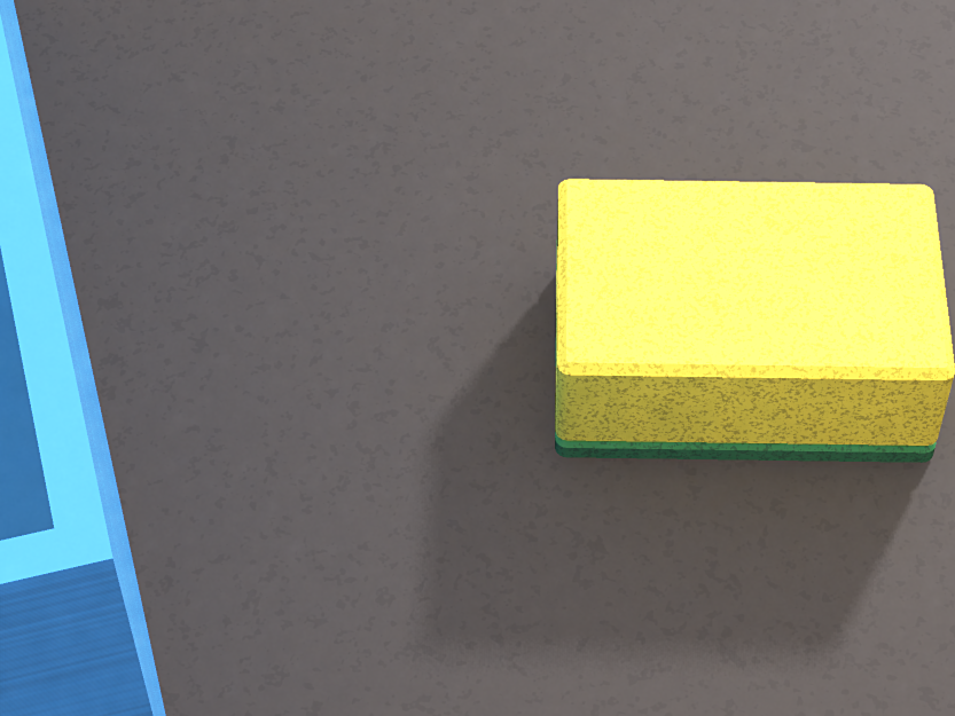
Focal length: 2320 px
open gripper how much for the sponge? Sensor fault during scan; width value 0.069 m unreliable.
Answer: 0.089 m
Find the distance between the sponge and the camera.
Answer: 0.524 m
